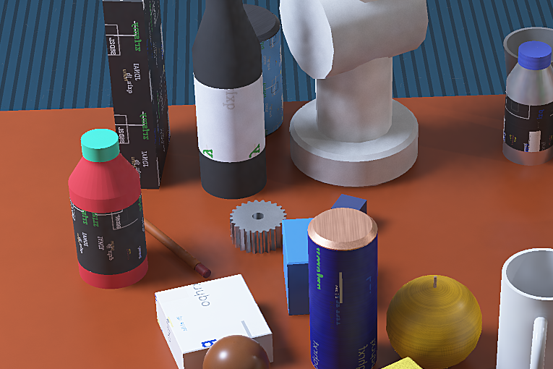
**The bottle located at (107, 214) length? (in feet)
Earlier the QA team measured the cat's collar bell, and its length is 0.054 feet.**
0.5

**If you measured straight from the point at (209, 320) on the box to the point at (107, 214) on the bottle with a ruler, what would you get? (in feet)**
0.4

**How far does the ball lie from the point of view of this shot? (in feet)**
4.4

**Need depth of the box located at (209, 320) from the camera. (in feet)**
4.6

